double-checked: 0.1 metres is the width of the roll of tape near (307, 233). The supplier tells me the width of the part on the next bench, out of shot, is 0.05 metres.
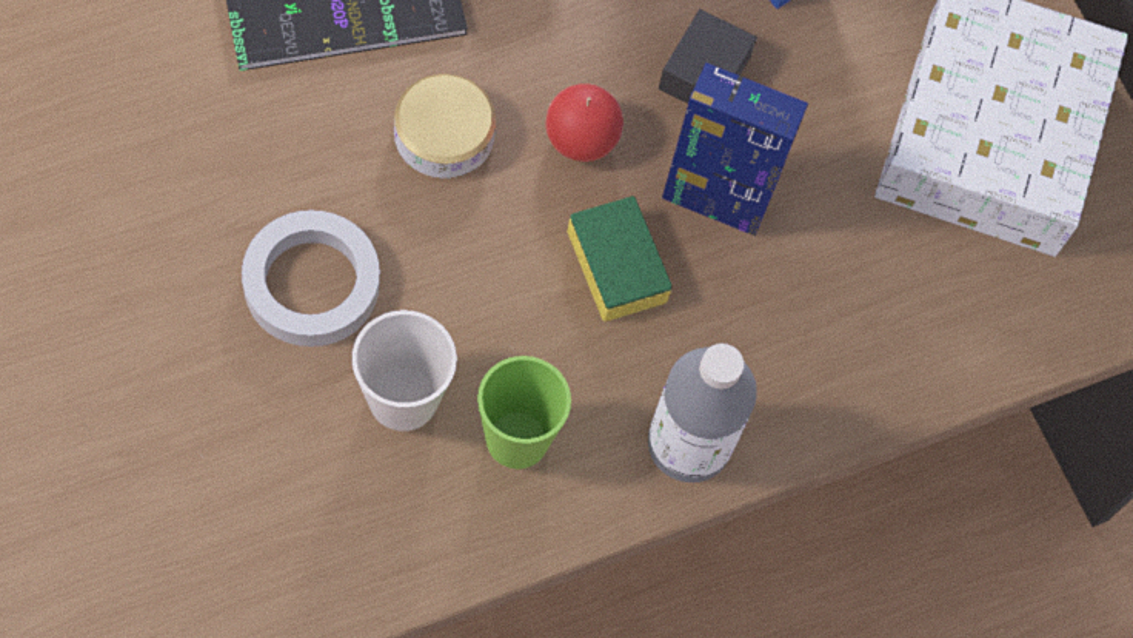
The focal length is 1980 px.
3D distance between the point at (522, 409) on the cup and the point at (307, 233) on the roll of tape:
0.21 metres
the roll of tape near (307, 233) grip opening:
0.1 metres
